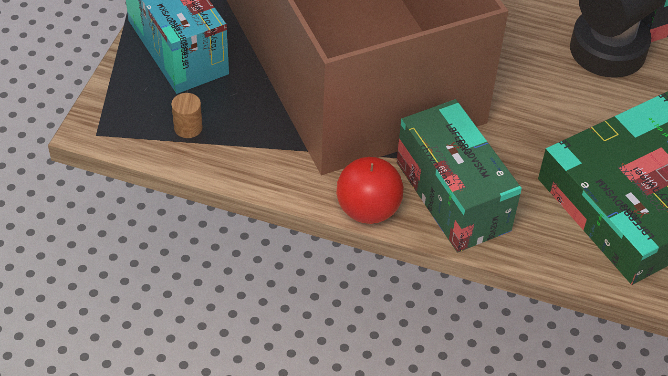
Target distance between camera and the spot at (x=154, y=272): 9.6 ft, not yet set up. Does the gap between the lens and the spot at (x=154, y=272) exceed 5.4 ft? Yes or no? yes
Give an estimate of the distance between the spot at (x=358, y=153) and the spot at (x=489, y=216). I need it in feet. 0.5 ft
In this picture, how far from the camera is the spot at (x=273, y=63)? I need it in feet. 4.5 ft
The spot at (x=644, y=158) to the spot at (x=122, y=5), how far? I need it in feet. 5.3 ft
